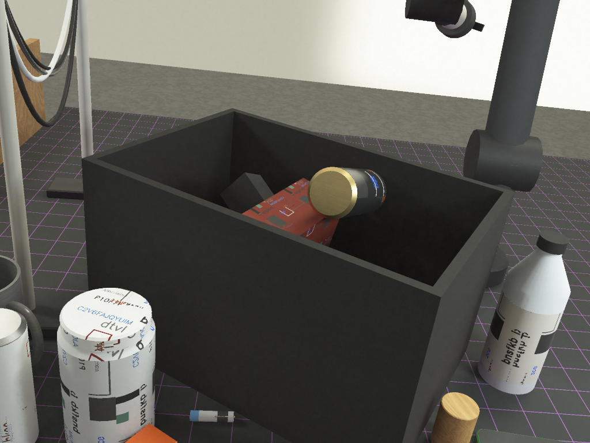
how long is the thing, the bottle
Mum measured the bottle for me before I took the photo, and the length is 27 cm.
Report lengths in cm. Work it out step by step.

Physical size = 27.0 cm (given)
So the length is 27.0 cm.
